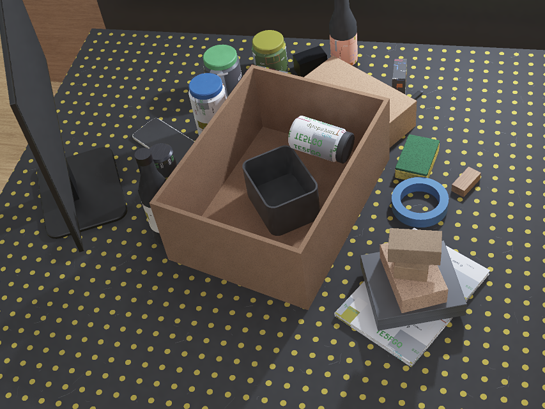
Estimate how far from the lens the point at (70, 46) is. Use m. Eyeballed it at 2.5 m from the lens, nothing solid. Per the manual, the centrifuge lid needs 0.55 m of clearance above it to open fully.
2.87

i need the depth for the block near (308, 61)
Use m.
1.84

